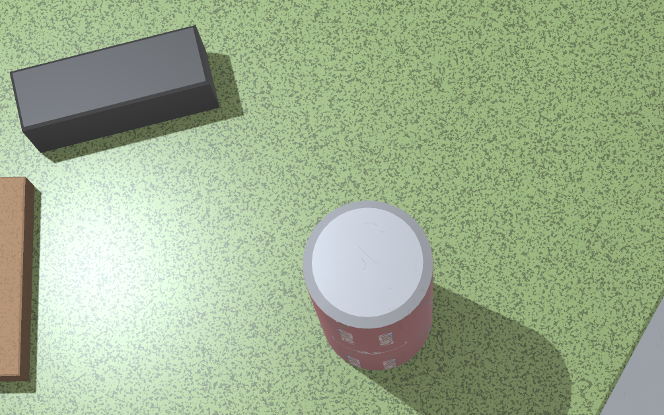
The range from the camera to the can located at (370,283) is 27 in.
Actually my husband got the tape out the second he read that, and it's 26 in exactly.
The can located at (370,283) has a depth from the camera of 26 in.
